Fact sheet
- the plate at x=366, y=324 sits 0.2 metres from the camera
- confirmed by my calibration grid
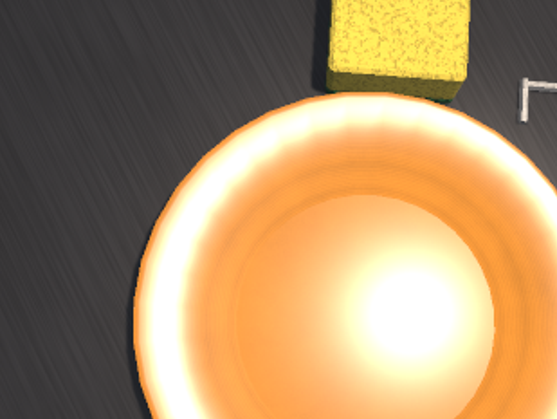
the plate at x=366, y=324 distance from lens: 0.2 metres
